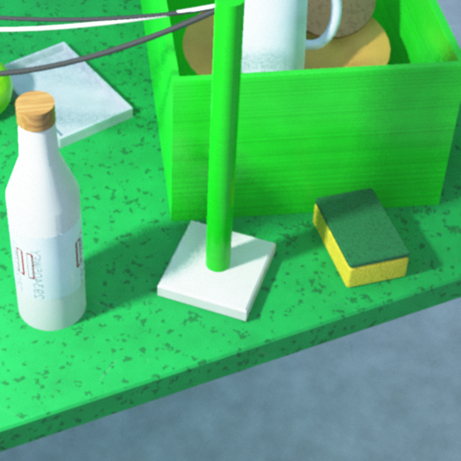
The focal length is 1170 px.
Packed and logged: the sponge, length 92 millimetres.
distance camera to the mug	1087 millimetres.
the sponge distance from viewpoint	1058 millimetres.
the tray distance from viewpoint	1268 millimetres.
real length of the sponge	92 millimetres.
